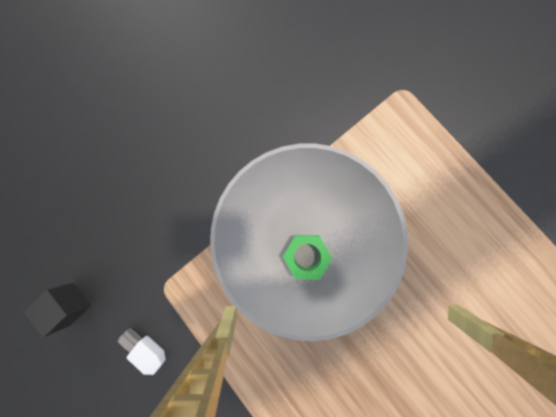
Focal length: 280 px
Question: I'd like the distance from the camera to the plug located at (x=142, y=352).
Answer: 0.231 m.

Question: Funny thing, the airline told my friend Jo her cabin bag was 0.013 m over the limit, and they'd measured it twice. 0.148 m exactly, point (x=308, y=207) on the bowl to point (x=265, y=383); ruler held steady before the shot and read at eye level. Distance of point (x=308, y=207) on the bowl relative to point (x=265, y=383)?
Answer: 0.148 m.

